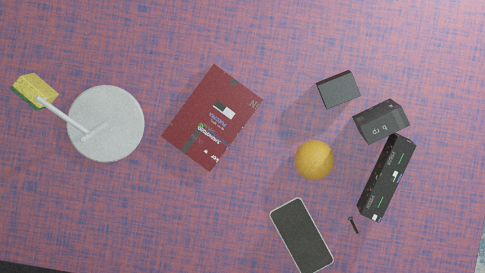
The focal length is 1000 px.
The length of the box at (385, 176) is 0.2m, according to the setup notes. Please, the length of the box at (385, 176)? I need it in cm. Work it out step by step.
Actual size ≈ 20.0 cm (your figure)
Answer: 20.0 cm
